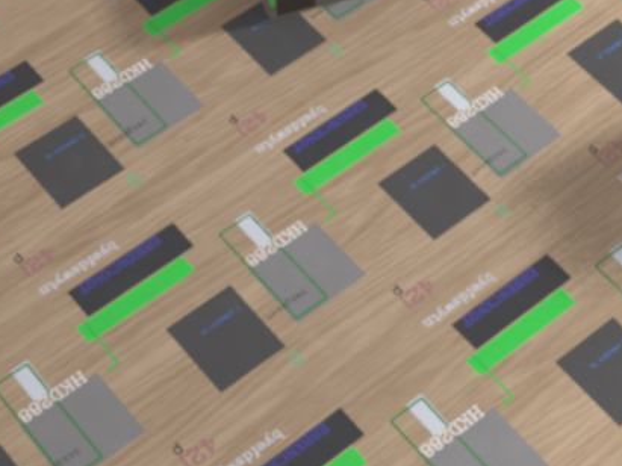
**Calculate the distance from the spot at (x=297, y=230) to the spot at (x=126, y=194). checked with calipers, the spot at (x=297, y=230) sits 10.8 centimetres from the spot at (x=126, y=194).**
10.8 centimetres

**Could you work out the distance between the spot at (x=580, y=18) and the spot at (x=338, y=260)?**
24.5 centimetres

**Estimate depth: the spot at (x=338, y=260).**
101.6 centimetres

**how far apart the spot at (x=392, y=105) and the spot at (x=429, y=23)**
7.1 centimetres

